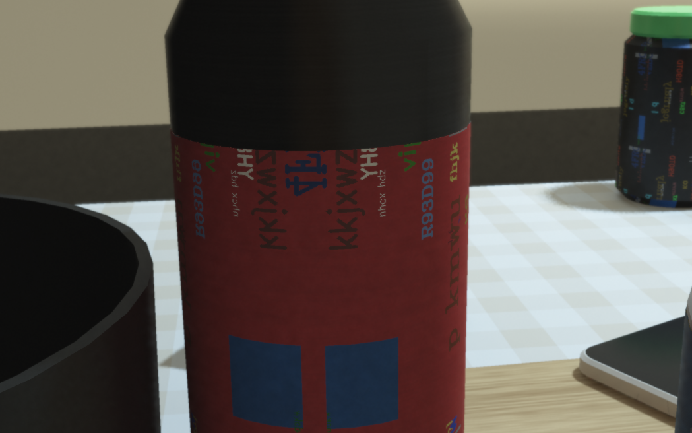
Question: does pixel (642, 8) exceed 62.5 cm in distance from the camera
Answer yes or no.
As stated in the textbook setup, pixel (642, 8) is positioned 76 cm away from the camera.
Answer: yes

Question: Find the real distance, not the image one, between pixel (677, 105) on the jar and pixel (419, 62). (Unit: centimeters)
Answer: 54.6

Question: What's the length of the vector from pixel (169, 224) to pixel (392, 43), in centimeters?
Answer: 52.7

